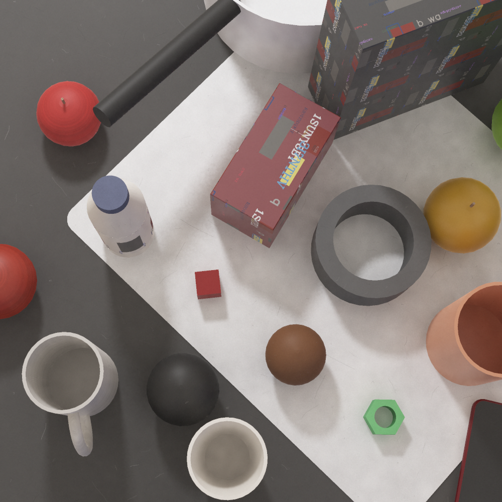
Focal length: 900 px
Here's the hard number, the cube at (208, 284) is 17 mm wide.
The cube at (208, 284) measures 17 mm across.
